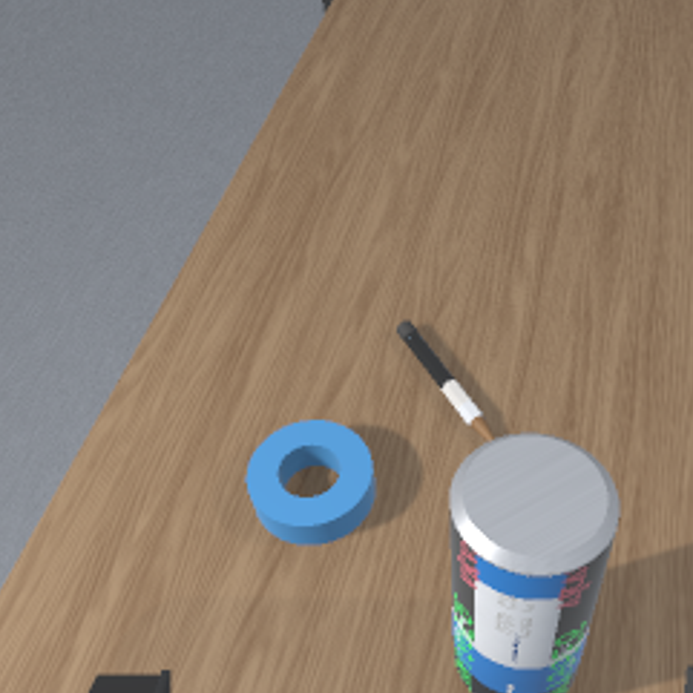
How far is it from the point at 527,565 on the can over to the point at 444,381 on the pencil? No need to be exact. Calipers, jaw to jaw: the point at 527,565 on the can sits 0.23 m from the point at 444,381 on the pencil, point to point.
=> 0.23 m
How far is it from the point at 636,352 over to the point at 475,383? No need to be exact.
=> Around 0.1 m
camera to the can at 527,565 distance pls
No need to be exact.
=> Around 0.26 m
